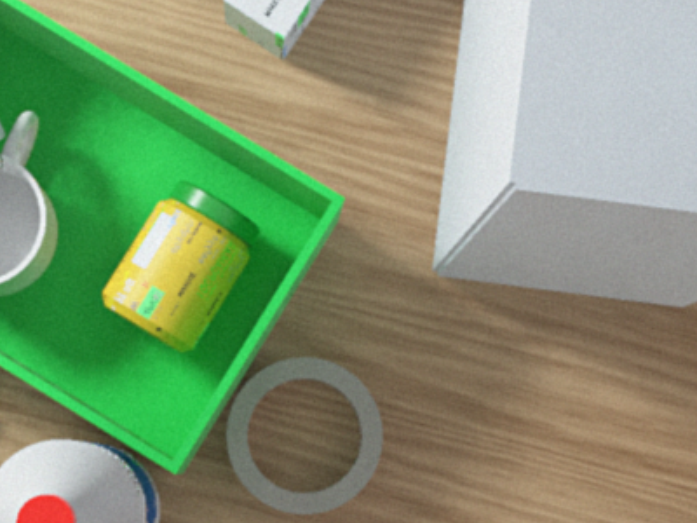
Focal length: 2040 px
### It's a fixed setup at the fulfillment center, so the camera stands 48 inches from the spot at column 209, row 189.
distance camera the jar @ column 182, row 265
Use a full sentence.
The distance between the lens and the jar @ column 182, row 265 is 45.4 inches.

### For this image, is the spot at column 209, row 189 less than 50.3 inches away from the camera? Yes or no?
Yes

